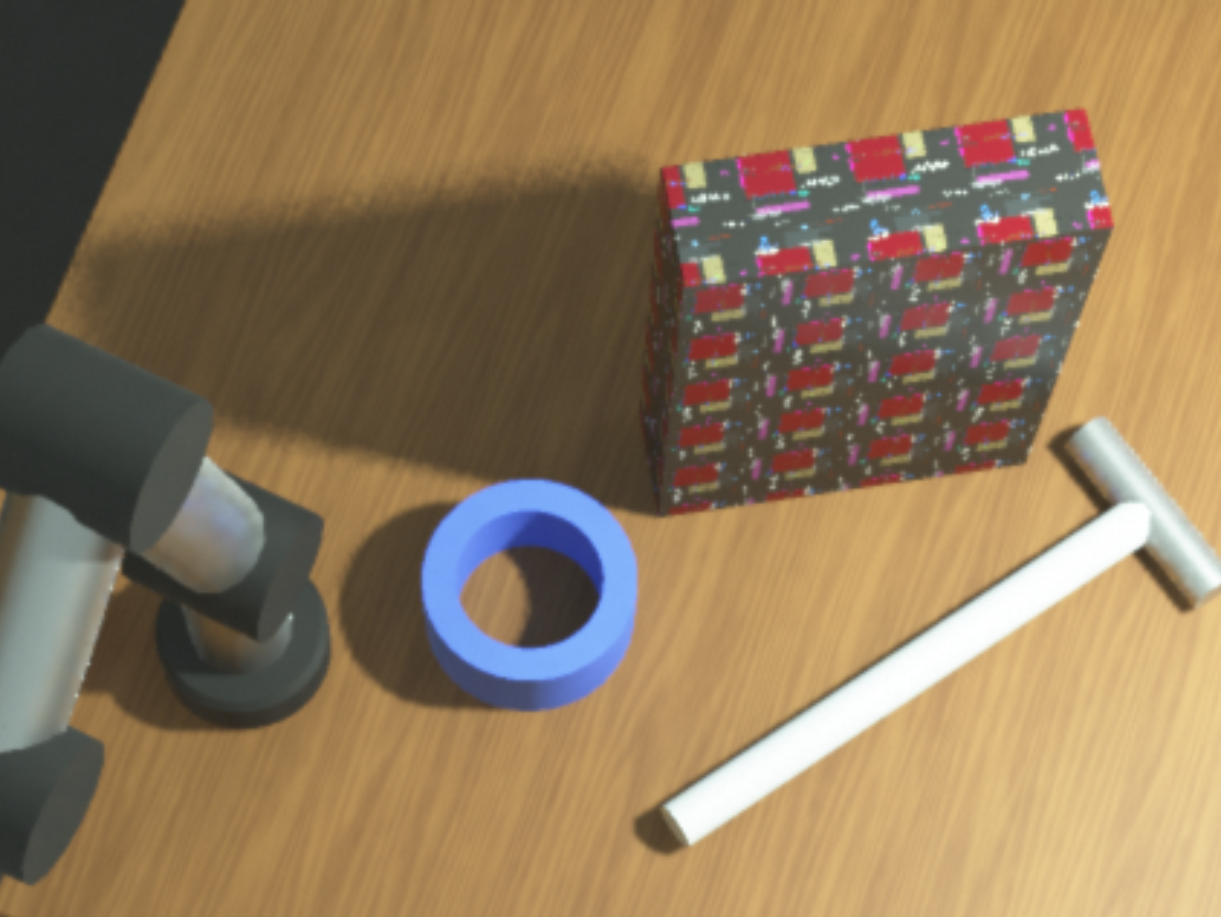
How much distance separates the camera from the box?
1.52m

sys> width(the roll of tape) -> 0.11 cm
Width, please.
It looks closer to 0.11m, so I'd double-check that 0.11 cm.

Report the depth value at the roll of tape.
1.69m

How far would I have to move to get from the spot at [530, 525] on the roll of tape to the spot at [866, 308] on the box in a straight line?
0.25m

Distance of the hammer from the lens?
1.68m

